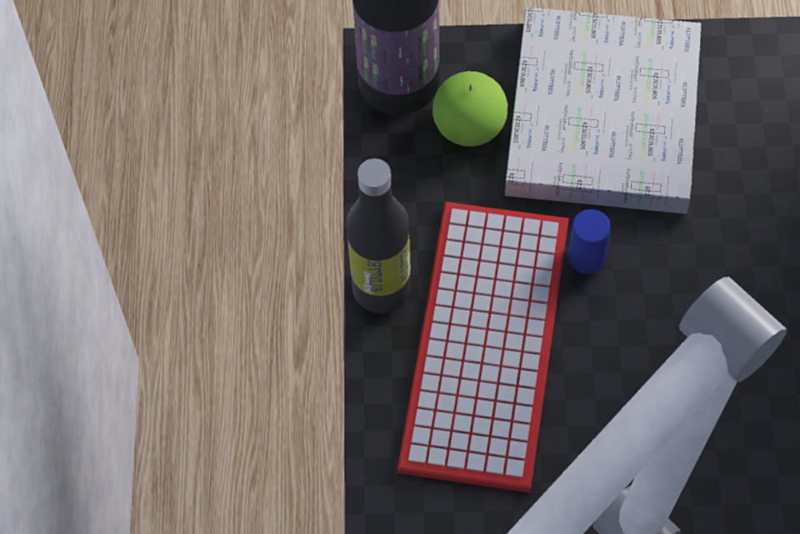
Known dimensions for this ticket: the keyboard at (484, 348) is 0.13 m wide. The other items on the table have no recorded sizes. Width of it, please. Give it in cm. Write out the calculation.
Real size = 13.0 cm (given)
There's nothing to calculate: the width is 13.0 cm.
